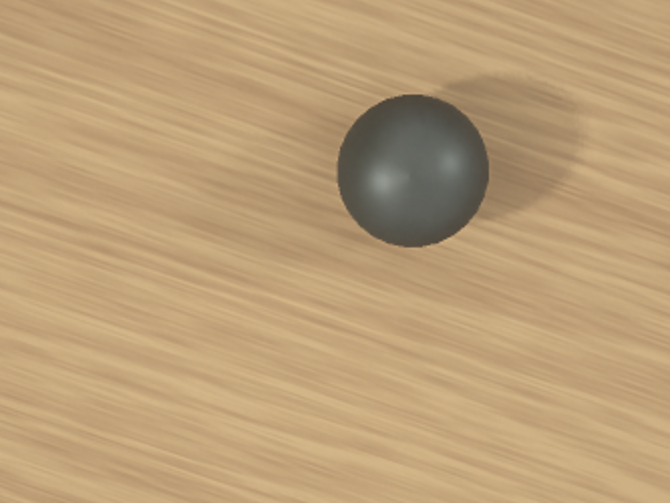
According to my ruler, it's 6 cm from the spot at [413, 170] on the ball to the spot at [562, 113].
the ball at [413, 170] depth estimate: 19.2 cm.
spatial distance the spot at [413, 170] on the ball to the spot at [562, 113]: 6 cm.
